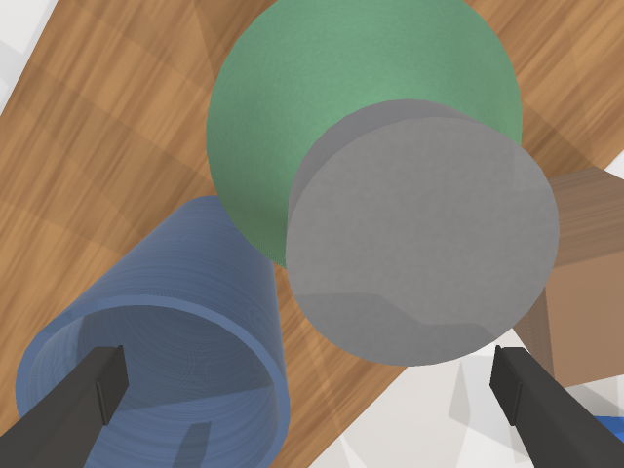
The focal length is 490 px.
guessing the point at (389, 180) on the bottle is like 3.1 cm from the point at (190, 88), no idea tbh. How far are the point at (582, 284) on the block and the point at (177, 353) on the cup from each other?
Roughly 15.4 cm
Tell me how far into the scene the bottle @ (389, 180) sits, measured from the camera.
Roughly 5 cm
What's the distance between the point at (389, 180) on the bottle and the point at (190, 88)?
Roughly 17.8 cm
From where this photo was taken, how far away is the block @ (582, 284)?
Roughly 16.5 cm
